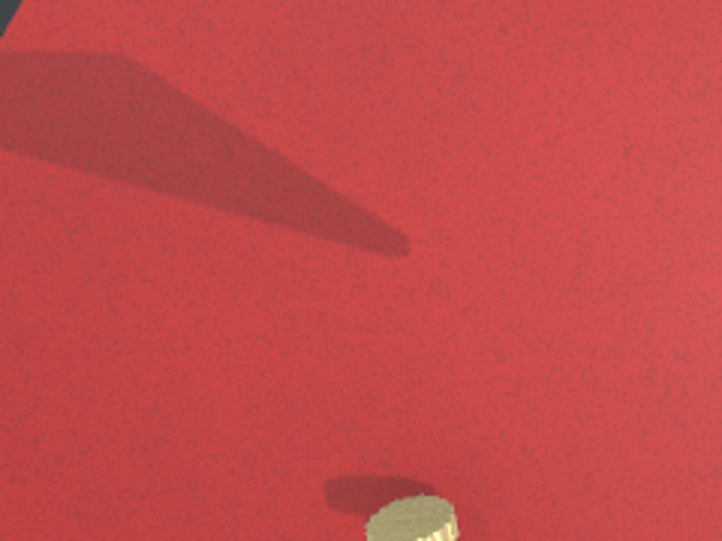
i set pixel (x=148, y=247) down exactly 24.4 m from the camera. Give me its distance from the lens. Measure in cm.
It looks closer to 24.4cm, so I'd double-check that 24.4 m.
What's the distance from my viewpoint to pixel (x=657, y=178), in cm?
21cm.
